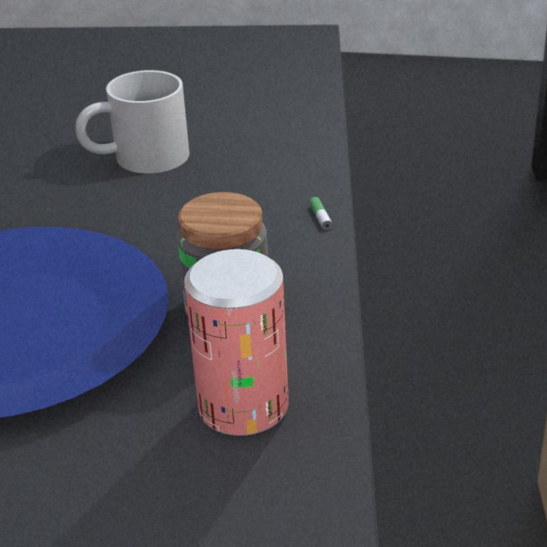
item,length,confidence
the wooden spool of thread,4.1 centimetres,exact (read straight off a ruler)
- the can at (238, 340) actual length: 13.3 centimetres
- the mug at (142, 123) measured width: 10.7 centimetres
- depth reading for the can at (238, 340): 70 centimetres
